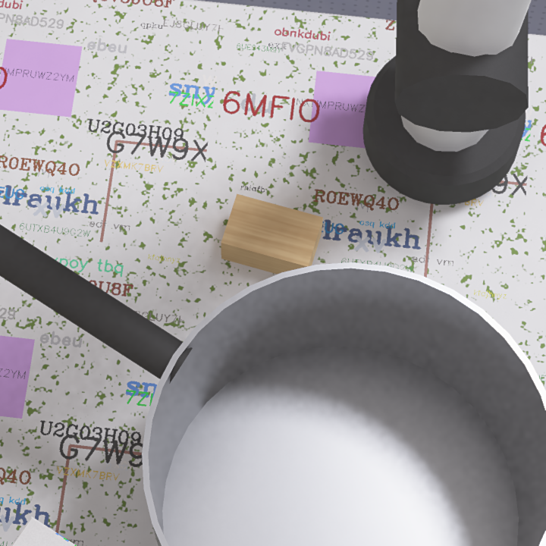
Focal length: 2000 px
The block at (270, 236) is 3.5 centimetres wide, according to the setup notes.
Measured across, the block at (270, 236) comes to 3.5 centimetres.
